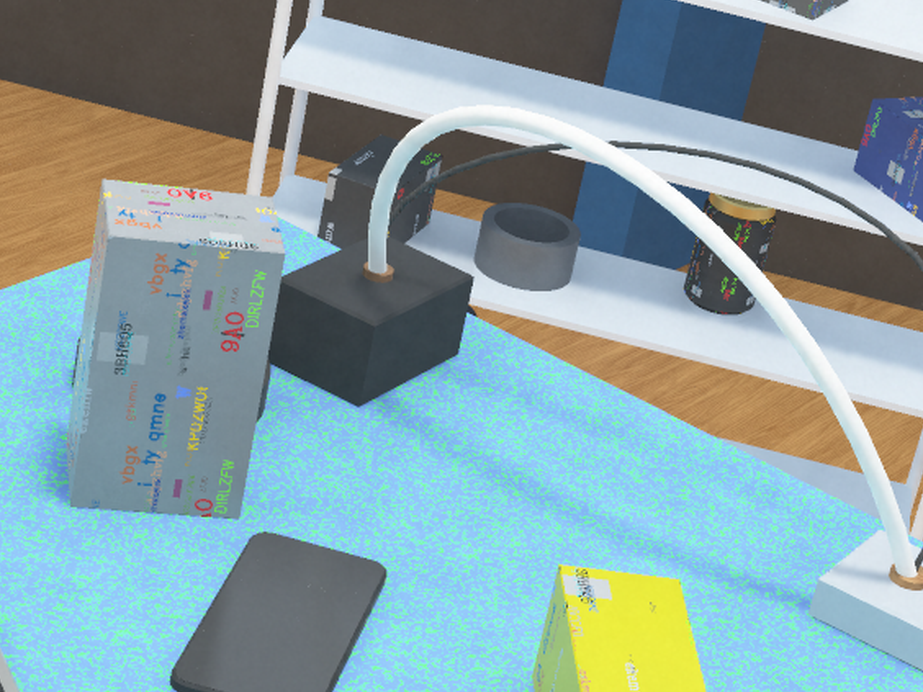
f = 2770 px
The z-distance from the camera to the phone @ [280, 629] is 1.43 metres.
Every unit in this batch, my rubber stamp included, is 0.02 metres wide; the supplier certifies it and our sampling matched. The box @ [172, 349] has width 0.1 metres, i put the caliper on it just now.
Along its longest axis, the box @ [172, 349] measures 0.18 metres.
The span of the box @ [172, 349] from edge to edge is 0.1 metres.
